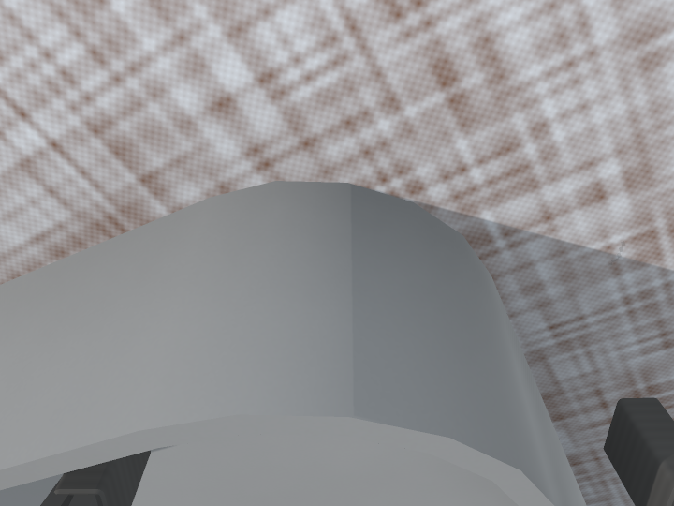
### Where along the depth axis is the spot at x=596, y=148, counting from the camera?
approx. 10.4 cm

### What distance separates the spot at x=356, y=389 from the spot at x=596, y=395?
approx. 10.9 cm

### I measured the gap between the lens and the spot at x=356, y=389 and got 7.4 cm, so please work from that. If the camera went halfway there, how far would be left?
3.7 cm

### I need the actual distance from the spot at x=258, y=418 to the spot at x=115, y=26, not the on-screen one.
approx. 6.5 cm

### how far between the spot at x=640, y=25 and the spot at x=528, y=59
approx. 1.7 cm

